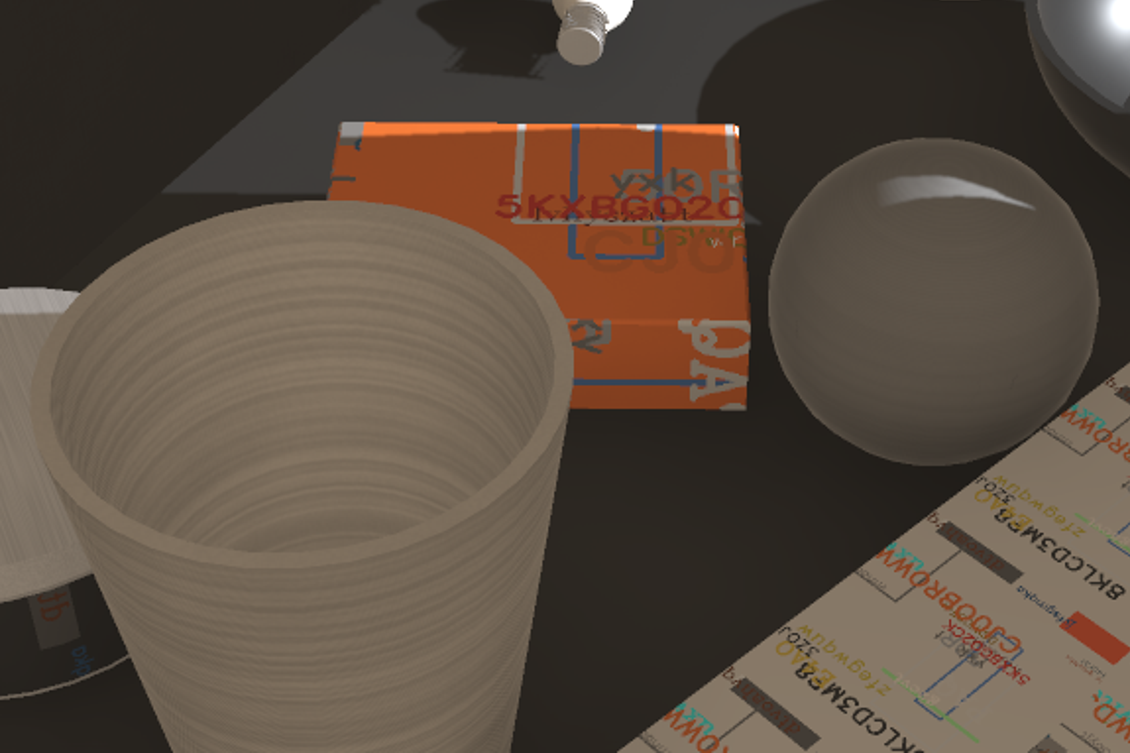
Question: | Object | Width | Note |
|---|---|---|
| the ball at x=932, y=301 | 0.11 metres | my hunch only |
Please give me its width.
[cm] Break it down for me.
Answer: Distance from the camera ≈ 43.4 cm
Edge pixels: (816, 185), (1048, 417)
Apparent size = sqrt((1048 - 816)^2 + (417 - 185)^2) = 328 px
Focal length ≈ 2190 px
Physical size = distance from the camera * apparent size / focal length = 43.4 * 328 / 2190 = 6.5 cm
